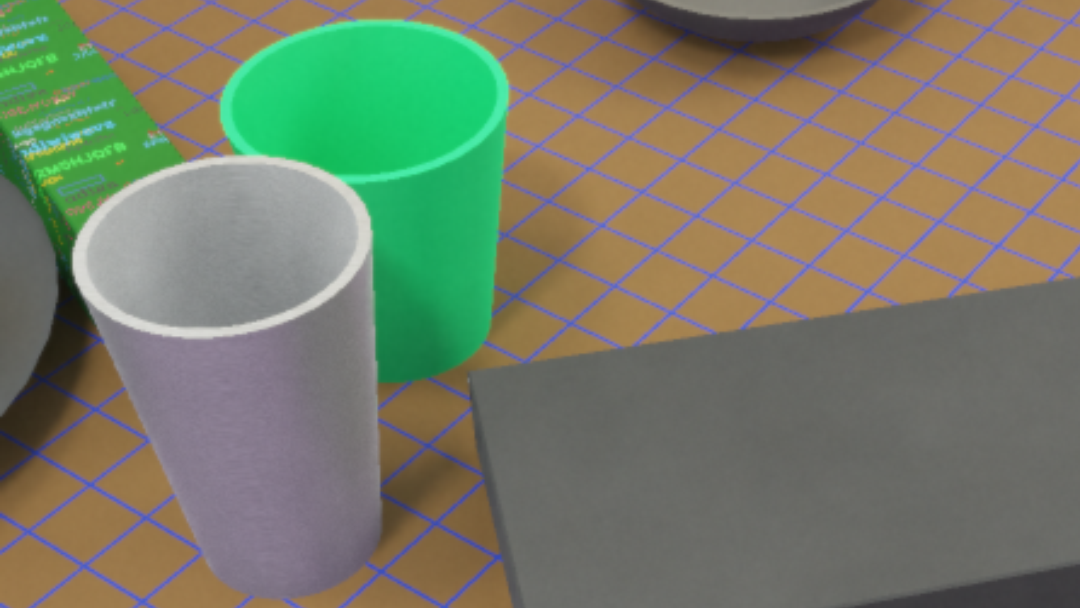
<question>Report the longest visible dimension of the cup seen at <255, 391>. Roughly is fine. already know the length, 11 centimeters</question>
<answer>11 centimeters.</answer>
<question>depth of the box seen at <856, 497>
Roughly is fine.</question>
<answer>48 centimeters.</answer>
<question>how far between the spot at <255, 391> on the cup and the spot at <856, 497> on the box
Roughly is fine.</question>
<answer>15 centimeters.</answer>
